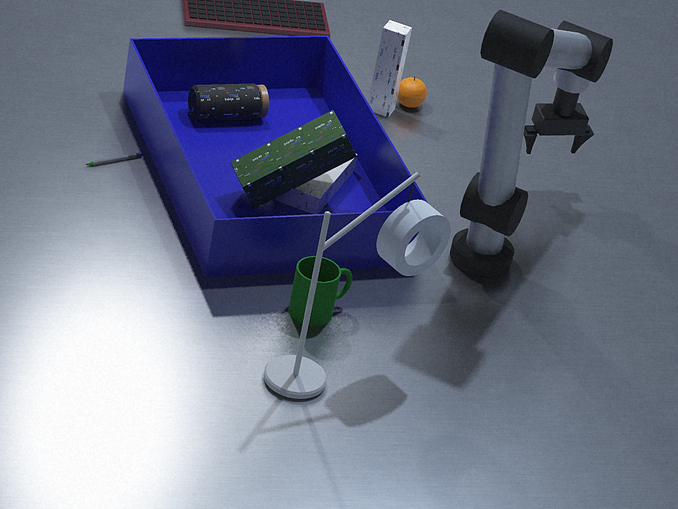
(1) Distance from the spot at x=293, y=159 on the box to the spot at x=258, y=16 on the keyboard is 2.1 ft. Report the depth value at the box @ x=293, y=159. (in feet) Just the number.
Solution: 11.8
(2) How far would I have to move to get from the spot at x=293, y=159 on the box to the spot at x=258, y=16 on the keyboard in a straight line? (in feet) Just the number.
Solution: 2.1
